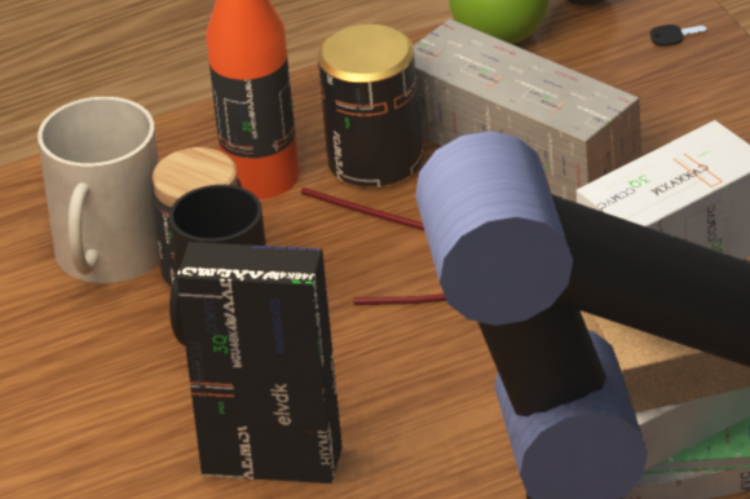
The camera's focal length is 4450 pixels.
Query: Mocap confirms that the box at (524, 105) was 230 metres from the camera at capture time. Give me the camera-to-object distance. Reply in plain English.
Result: 230 metres can't be right. It looks like about 3.42 metres.
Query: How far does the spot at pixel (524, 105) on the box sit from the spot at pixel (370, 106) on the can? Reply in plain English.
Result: That's roughly 0.12 metres.
